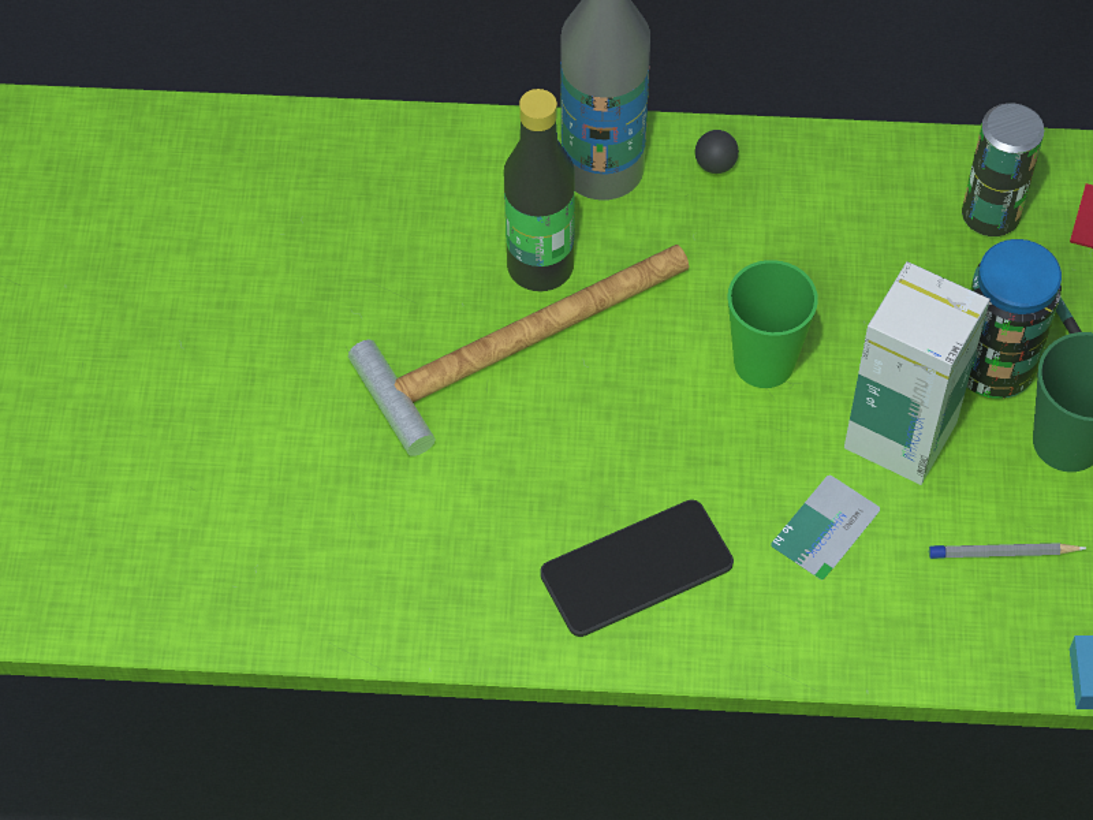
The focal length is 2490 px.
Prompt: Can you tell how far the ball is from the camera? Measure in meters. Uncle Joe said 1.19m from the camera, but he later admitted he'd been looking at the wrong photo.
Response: 2.23m

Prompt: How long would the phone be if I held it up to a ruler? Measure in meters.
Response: 0.15m

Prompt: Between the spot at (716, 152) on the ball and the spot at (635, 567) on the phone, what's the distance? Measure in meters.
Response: 0.41m

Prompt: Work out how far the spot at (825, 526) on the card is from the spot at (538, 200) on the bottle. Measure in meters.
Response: 0.36m

